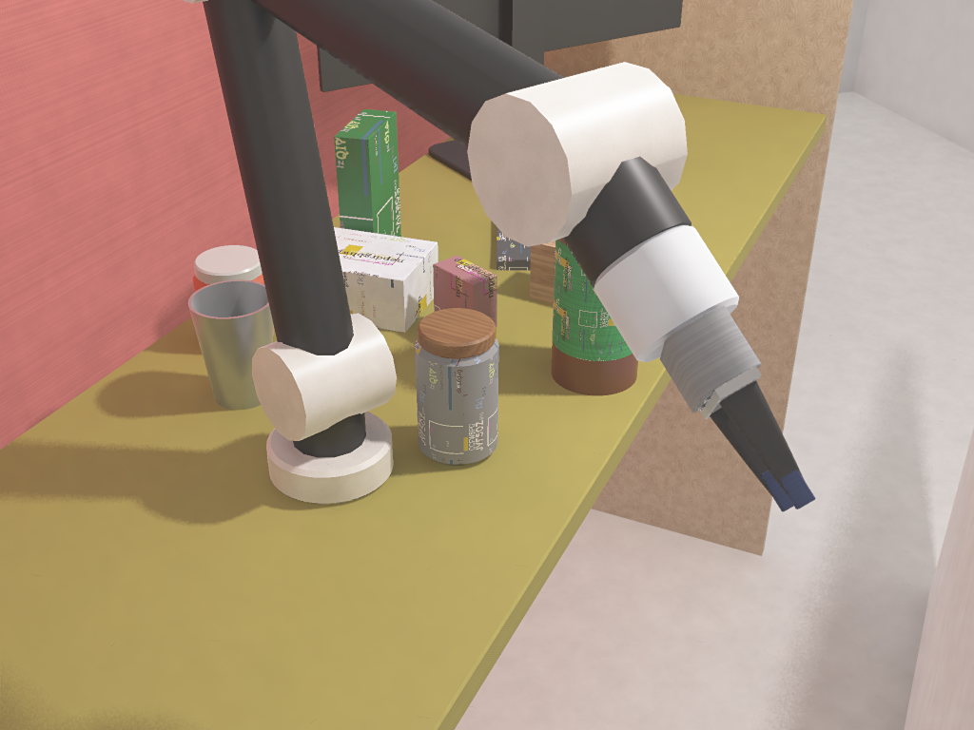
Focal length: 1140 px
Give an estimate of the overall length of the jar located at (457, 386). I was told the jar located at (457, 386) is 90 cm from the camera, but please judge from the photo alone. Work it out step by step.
Depth ~ 101.1 cm
Edges: (456, 308), (456, 465)
Span in pixels = 465 - 308 = 157 px
True span = depth * span in pixels / focal length = 101.1 * 157 / 1140 = 13.9 cm
